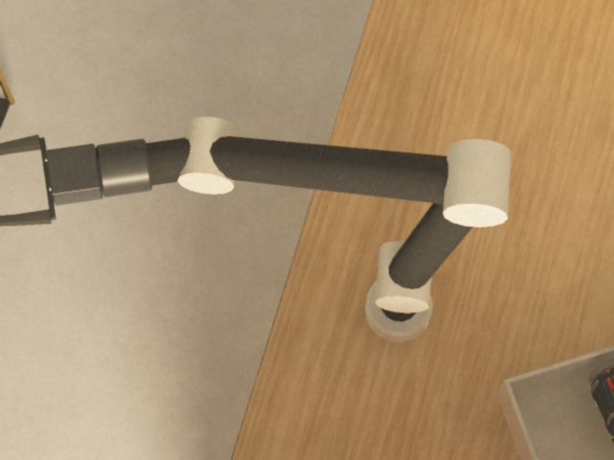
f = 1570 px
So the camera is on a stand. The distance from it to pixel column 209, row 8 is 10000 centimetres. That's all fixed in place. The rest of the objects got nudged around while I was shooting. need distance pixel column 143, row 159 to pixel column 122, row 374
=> 99 centimetres
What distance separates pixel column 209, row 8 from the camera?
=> Roughly 293 centimetres. The 10000 centimetres figure must have the wrong number or unit.
